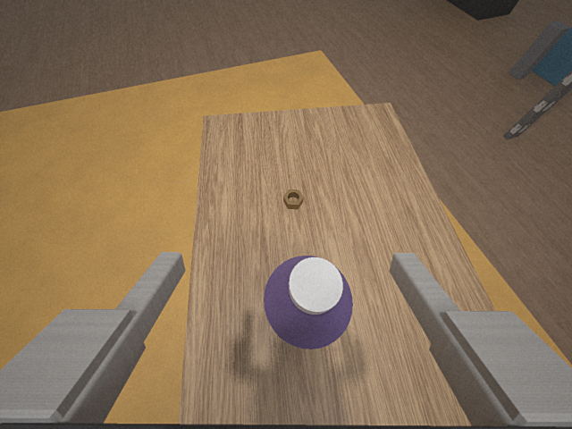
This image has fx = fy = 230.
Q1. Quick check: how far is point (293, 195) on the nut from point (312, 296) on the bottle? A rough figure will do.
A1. 9 in

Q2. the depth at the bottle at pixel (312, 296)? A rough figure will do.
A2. 5 in

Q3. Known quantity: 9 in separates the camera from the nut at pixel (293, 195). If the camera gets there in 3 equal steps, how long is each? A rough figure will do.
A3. 3 in

